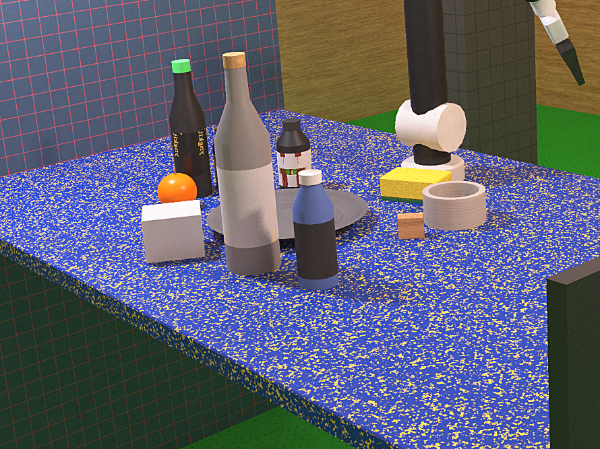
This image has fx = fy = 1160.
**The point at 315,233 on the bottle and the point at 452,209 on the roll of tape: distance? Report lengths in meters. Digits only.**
0.3

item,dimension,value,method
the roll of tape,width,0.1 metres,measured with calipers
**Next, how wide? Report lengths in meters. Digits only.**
0.1

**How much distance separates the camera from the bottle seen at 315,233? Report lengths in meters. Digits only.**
1.6

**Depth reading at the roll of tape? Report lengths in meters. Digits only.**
1.9

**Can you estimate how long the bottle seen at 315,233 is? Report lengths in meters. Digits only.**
0.2

